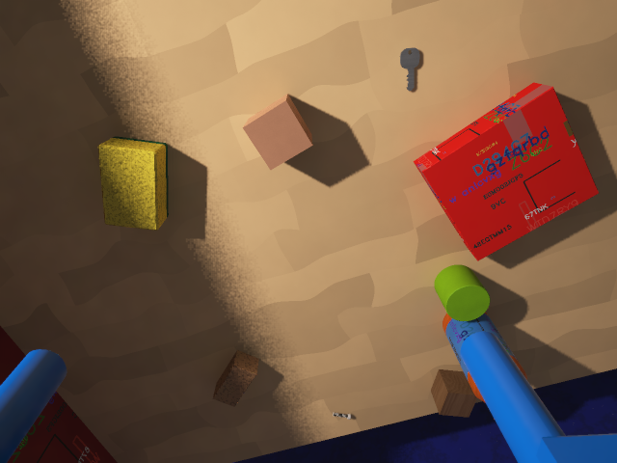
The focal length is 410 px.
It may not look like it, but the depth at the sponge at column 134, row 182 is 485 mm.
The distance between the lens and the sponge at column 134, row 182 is 485 mm.
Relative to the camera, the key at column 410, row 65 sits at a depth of 470 mm.
